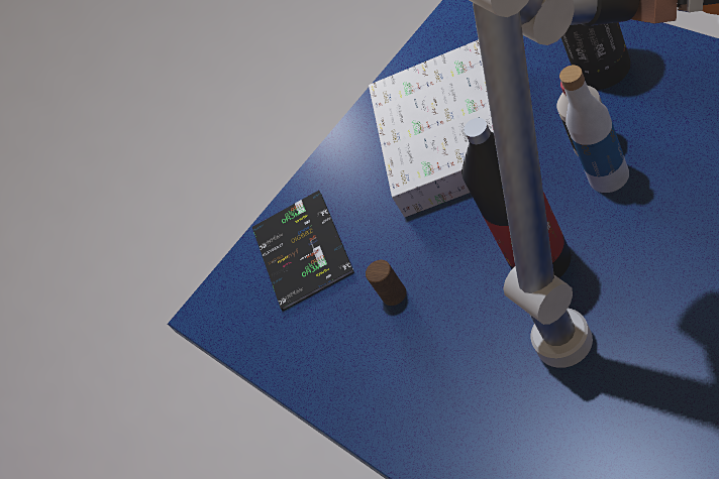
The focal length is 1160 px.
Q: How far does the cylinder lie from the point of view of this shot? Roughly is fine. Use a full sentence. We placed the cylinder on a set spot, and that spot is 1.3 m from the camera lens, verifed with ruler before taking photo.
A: Relative to the camera, the cylinder sits at a depth of 1.3 m.
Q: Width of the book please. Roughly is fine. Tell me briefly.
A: In reality, the book is 0.1 m wide.
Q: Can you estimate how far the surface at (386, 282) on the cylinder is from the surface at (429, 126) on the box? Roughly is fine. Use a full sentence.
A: From the surface at (429, 126) on the box to the surface at (386, 282) on the cylinder it is 0.2 m.
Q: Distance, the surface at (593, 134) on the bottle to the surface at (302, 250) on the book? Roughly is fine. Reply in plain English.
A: Straight-line distance, the surface at (593, 134) on the bottle to the surface at (302, 250) on the book: 0.4 m.
